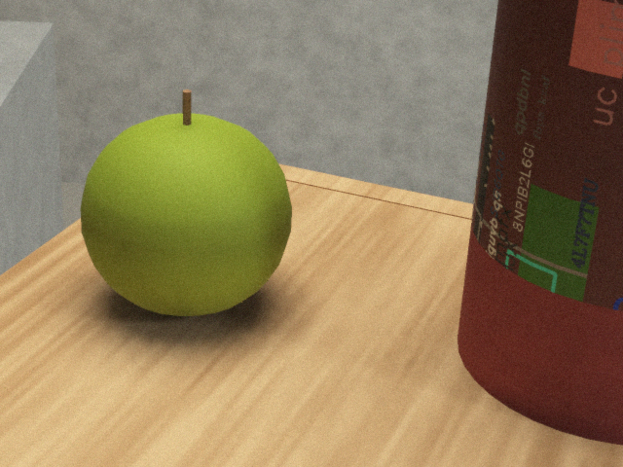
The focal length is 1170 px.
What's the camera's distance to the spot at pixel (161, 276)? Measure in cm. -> Roughly 33.1 centimeters.
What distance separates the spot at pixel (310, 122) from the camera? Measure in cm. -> It's about 325.7 centimeters away.
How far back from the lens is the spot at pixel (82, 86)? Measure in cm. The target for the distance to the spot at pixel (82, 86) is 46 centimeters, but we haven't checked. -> The spot at pixel (82, 86) sits about 325.9 centimeters away.
